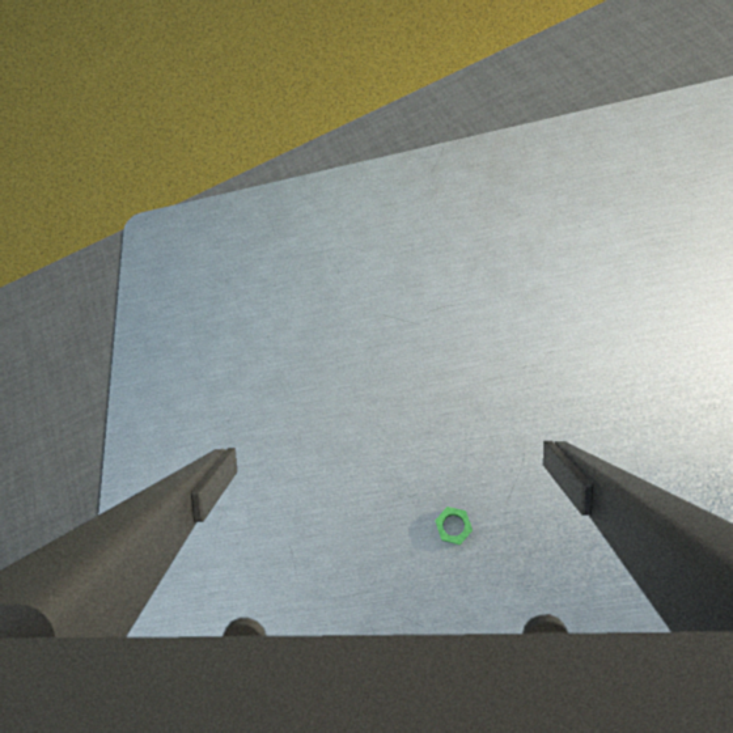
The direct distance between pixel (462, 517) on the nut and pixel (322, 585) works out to 3.7 inches.
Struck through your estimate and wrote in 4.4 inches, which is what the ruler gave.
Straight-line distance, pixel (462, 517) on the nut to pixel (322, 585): 4.4 inches.
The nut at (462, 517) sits 14.1 inches from the camera.
